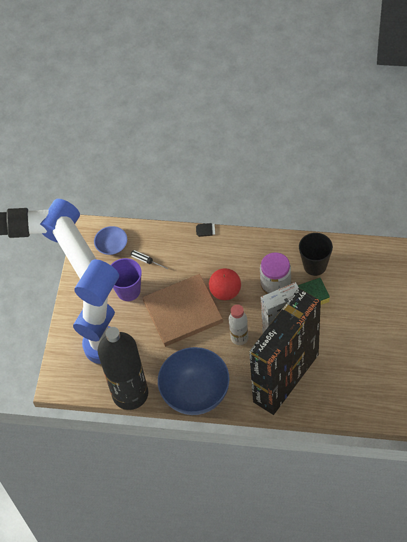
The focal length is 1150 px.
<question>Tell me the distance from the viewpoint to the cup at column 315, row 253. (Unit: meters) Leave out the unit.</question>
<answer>2.9</answer>
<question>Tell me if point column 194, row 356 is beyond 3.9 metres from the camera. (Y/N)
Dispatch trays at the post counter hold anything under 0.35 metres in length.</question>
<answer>N.</answer>
